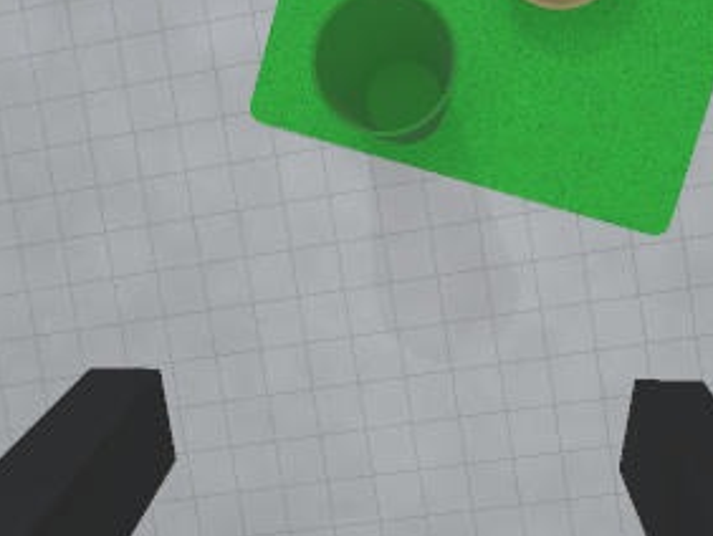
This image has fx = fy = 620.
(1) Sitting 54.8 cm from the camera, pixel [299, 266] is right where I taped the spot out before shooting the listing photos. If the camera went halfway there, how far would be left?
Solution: 27.4 cm
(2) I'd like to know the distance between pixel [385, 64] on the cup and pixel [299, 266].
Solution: approx. 18.4 cm
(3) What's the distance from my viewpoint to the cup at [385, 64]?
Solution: approx. 52.1 cm
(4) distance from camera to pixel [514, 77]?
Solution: approx. 50.7 cm
